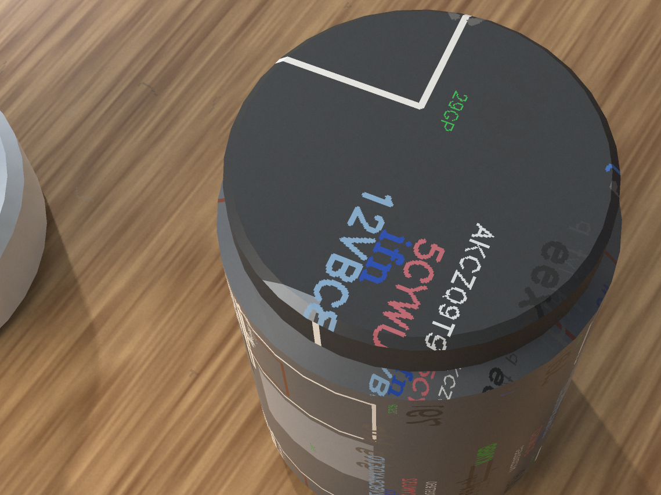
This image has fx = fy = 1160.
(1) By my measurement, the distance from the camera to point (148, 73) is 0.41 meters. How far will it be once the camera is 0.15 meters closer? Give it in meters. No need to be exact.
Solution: 0.26 meters
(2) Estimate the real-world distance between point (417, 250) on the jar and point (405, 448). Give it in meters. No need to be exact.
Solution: 0.06 meters
